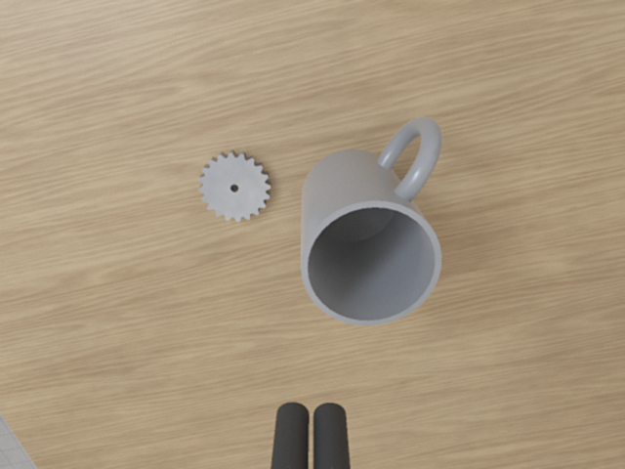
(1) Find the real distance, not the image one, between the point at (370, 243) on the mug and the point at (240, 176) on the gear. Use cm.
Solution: 9.5 centimetres.
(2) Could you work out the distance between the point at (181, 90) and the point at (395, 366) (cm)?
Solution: 25.5 centimetres.
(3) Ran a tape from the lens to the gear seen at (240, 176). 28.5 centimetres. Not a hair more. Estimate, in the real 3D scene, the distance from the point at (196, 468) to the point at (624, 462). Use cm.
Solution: 38.3 centimetres.
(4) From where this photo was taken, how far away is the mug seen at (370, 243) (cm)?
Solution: 30 centimetres.
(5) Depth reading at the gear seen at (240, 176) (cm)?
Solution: 28.5 centimetres.
